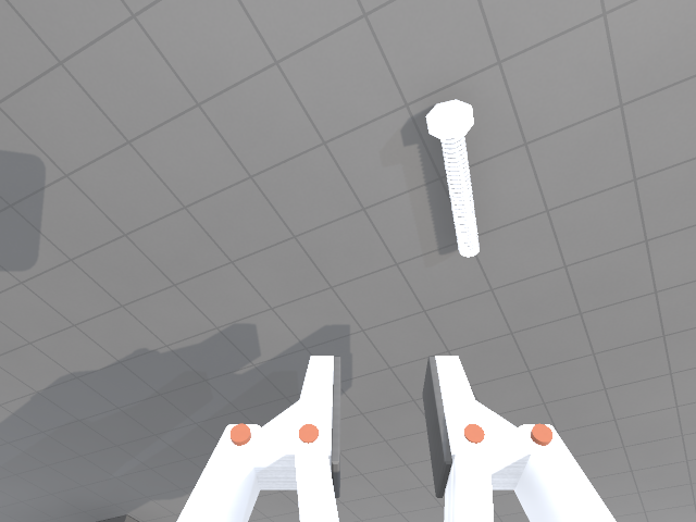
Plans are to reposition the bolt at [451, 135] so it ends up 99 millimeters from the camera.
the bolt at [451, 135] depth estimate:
120 millimeters
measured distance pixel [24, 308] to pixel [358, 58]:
144 millimeters
